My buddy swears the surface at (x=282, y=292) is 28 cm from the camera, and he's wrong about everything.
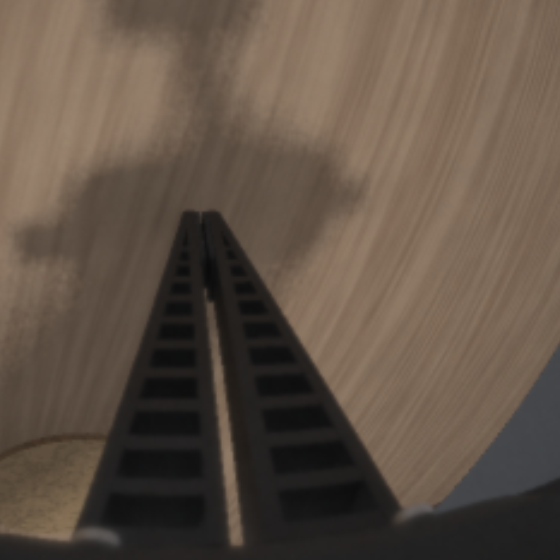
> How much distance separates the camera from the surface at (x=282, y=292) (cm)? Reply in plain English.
20.8 cm from the camera.
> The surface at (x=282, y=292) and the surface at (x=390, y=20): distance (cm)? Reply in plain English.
Straight line: 11.6 cm.
